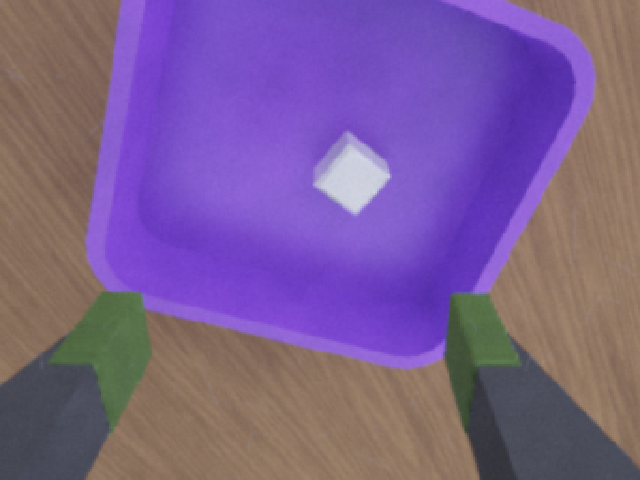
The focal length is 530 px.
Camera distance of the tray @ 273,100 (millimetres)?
186 millimeters.
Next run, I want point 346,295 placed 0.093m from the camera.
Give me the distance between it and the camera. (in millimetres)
221 millimeters.
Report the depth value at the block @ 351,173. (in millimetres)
179 millimeters.
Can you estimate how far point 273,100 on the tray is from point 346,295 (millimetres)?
84 millimeters.
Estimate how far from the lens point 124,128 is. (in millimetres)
156 millimeters.
